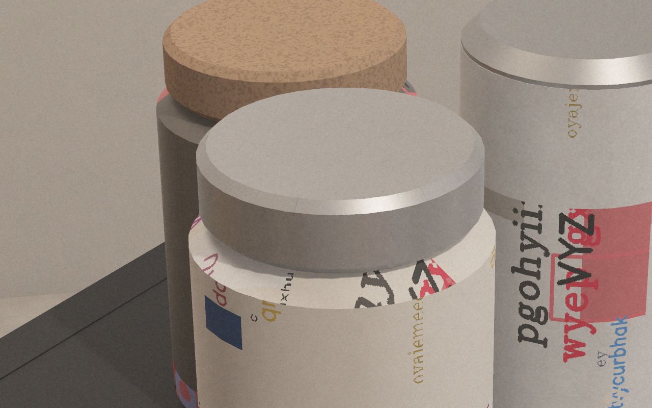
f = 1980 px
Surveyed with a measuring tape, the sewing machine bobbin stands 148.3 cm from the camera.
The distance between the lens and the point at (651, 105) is 40.6 cm.
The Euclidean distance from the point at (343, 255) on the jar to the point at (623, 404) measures 10.6 cm.
